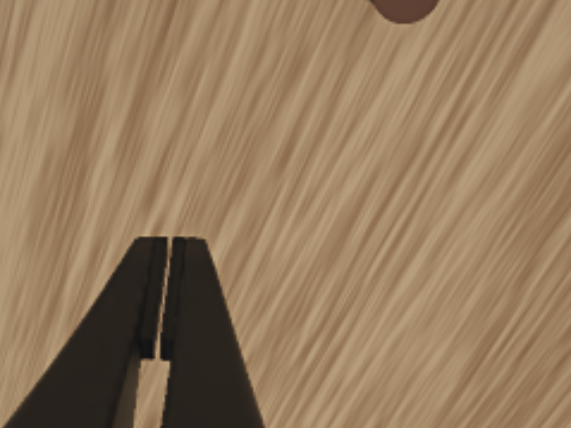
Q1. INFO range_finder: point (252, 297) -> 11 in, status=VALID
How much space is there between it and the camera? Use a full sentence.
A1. The distance between the lens and point (252, 297) is 11 in.

